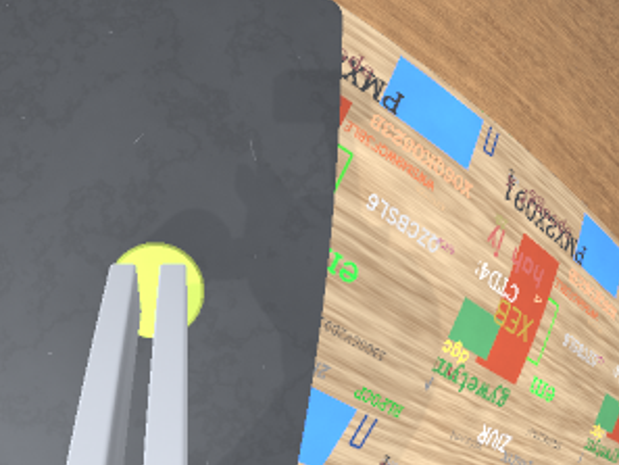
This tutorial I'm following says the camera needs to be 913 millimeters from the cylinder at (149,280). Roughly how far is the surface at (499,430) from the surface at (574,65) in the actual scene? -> 1453 millimeters.
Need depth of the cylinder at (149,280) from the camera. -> 176 millimeters.
